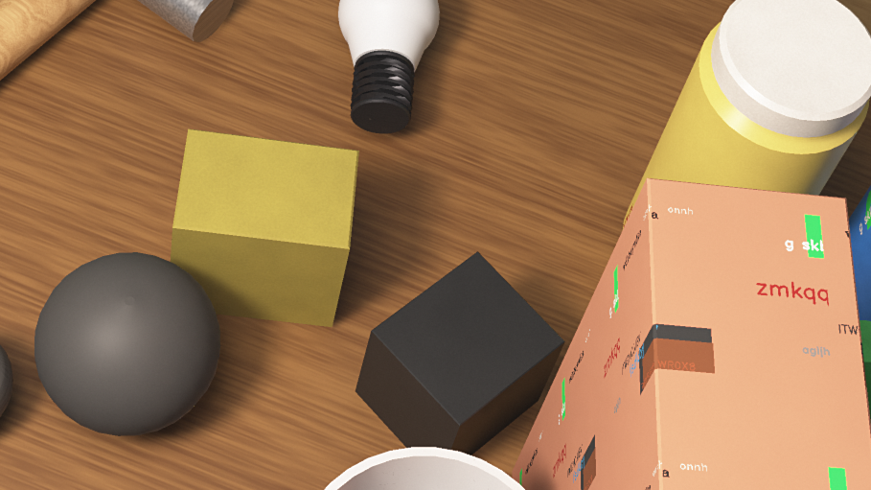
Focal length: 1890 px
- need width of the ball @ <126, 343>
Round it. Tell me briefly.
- Something like 0.06 m.
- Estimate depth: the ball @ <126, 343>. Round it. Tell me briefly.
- I'd say 0.66 m.
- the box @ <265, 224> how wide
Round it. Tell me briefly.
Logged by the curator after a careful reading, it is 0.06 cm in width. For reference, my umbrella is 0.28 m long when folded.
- I think there's been a mix-up: it looks like 0.06 m, not 0.06 cm.
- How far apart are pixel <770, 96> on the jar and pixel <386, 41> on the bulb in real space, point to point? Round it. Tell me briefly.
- Approximately 0.19 m.
